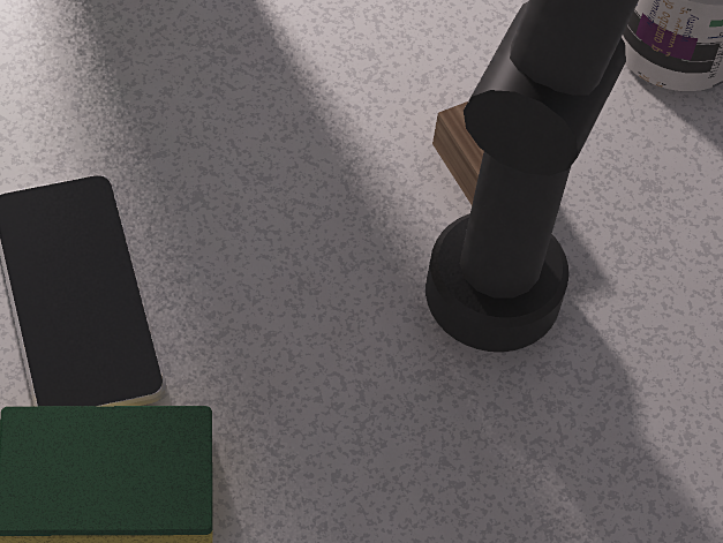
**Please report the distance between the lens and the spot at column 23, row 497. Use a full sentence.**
The camera is separated from the spot at column 23, row 497 by 994 mm.

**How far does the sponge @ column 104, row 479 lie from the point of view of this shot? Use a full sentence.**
Relative to the camera, the sponge @ column 104, row 479 sits at a depth of 1003 mm.

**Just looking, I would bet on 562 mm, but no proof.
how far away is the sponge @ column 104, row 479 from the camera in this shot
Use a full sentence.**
Seen from the camera, the sponge @ column 104, row 479 lies at a depth of 1003 mm.

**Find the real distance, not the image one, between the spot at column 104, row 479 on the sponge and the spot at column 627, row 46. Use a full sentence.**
The vector from the spot at column 104, row 479 on the sponge to the spot at column 627, row 46 has a length of 420 mm.

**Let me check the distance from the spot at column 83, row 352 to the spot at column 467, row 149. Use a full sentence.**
From the spot at column 83, row 352 to the spot at column 467, row 149 it is 248 mm.

